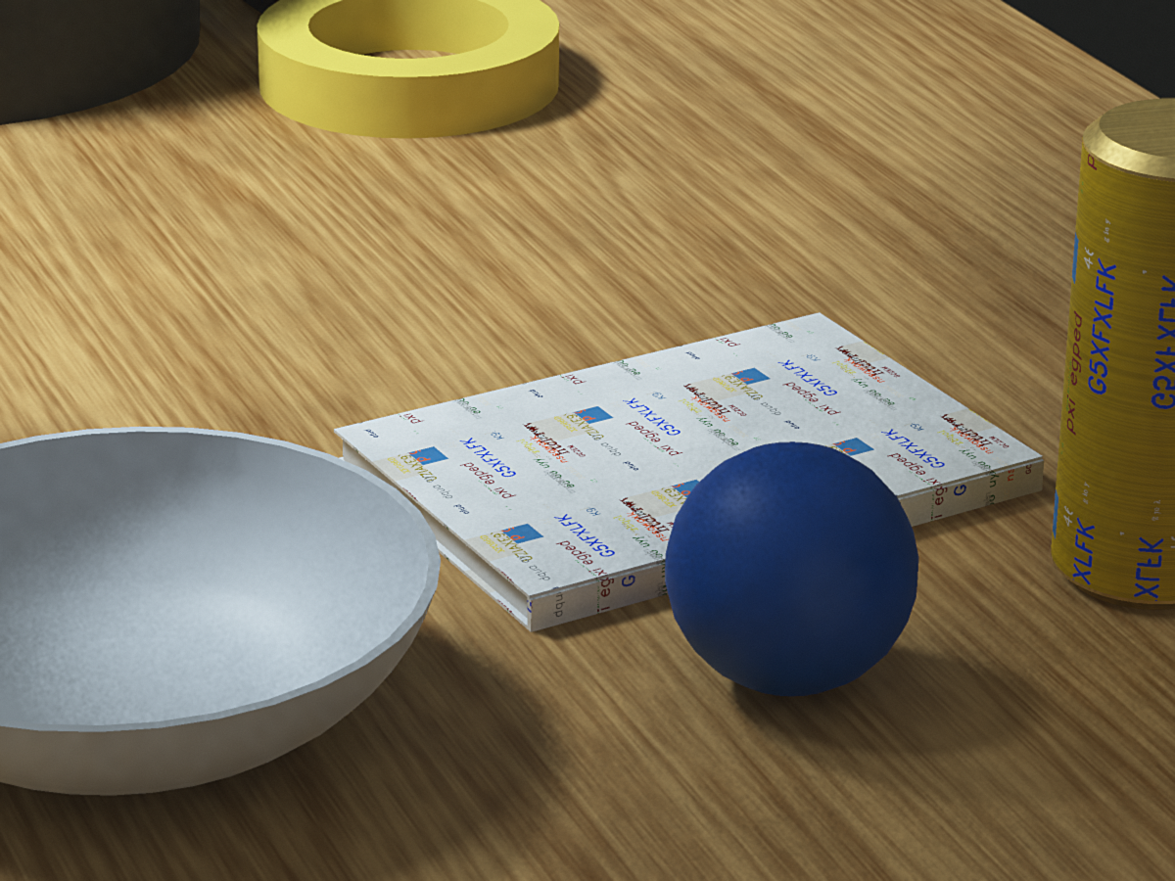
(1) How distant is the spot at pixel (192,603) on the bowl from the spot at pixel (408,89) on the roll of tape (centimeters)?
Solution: 36.9
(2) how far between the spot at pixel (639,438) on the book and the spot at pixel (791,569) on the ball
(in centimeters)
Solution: 16.1
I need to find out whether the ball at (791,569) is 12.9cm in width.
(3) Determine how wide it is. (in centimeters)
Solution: 6.5
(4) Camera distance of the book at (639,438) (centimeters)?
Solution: 104.3
